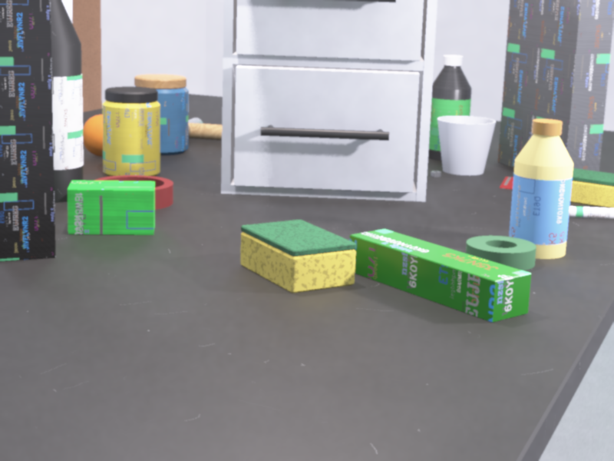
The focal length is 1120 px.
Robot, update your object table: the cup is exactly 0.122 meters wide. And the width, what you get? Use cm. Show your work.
Real size = 12.2 cm (given)
Answer: 12.2 cm
